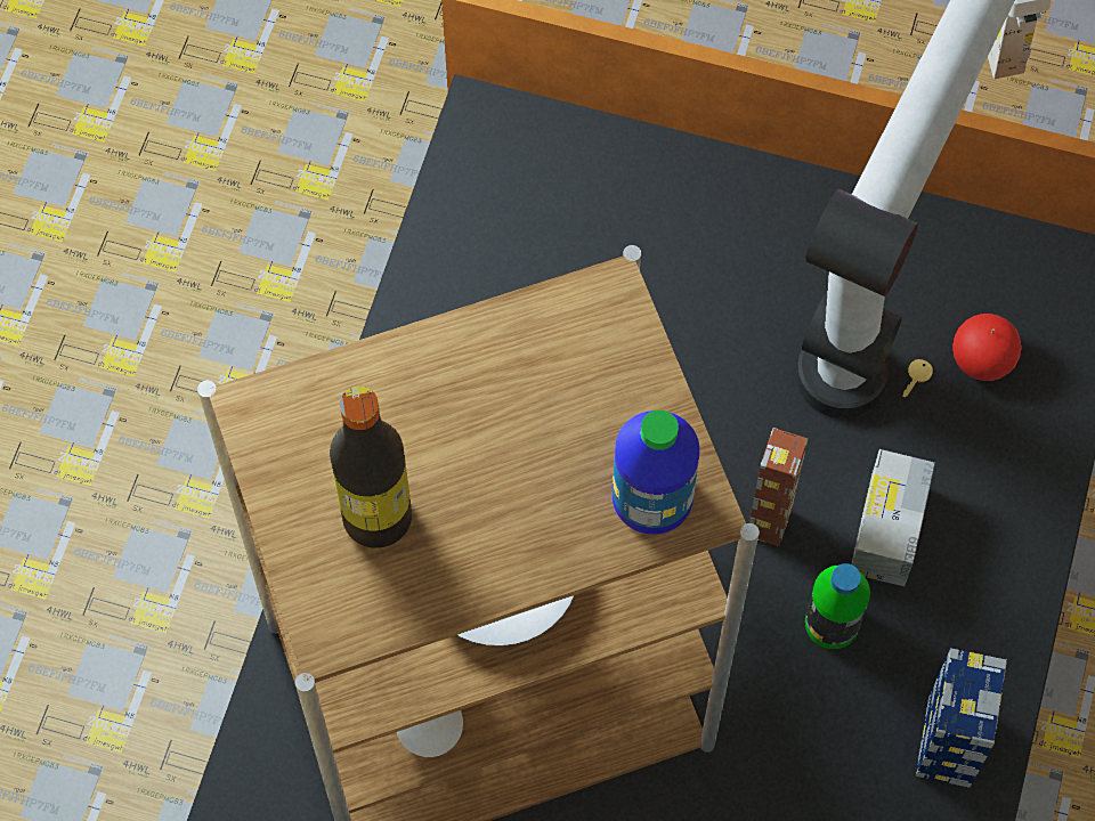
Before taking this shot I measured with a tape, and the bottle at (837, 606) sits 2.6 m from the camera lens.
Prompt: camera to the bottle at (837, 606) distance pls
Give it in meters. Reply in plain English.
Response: Seen from the camera, the bottle at (837, 606) lies at a depth of 2.6 m.

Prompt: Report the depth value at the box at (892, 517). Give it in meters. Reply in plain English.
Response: Along the camera's viewing axis, the box at (892, 517) is 2.68 m out.

